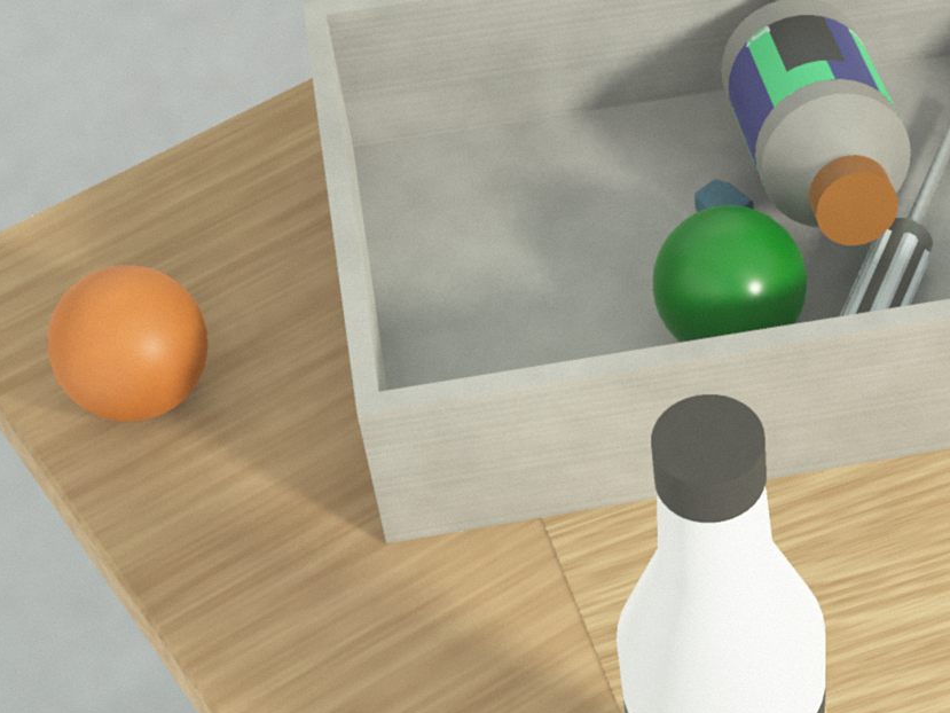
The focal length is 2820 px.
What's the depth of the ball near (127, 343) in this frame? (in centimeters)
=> Around 99.7 centimeters.
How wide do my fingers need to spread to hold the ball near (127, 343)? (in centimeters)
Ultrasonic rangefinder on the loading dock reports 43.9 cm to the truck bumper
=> Around 5.5 centimeters.
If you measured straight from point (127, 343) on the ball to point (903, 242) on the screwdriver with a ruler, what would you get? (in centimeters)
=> Around 28.4 centimeters.
